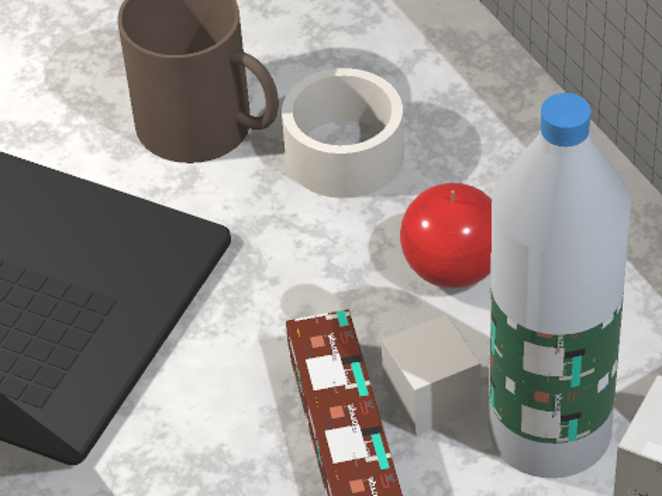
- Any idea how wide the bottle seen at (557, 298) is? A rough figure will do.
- It measures about 9 centimetres.
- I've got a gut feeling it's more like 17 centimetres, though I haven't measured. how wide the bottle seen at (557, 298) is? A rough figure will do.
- Close to 9 centimetres.
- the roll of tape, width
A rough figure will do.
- I'd estimate 9 centimetres.
